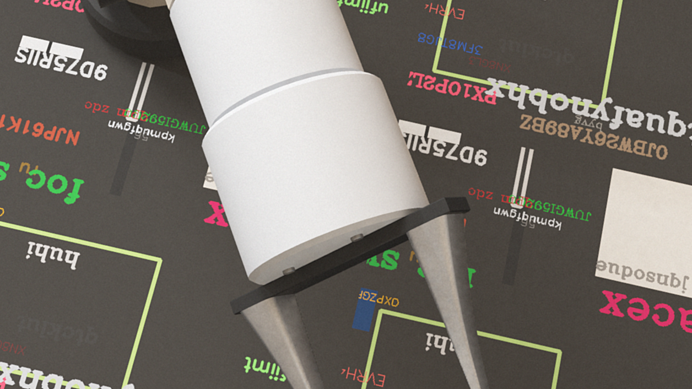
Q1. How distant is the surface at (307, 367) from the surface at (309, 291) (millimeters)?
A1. Roughly 321 millimeters.

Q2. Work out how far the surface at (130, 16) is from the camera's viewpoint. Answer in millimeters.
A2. About 839 millimeters.

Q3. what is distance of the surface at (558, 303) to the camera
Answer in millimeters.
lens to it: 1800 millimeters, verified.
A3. Depth: 1800 millimeters.

